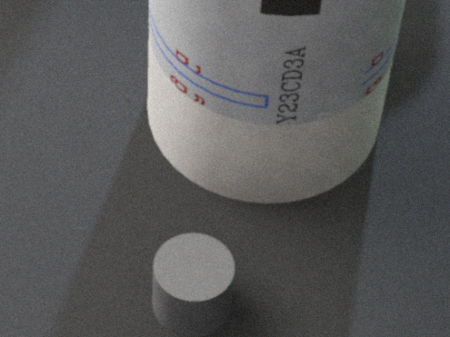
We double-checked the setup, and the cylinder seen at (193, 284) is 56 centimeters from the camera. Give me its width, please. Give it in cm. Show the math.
Depth ≈ 56.0 cm (as stated)
Opposite edges: (153, 285), (232, 285)
Span in the image = 232 - 153 = 79 px
Focal length ≈ 1600 px
Physical span = depth * span in the image / focal length = 56.0 * 79 / 1600 = 2.8 cm
